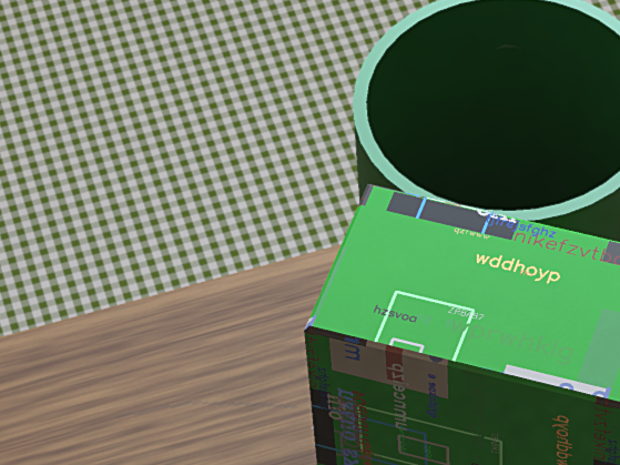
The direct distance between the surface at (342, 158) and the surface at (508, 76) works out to 97.8 cm.
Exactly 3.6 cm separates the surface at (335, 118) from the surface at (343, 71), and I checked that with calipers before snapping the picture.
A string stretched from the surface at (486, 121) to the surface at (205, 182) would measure 96.3 cm.
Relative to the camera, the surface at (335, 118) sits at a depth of 168.2 cm.
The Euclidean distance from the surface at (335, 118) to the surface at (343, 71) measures 3.6 cm.
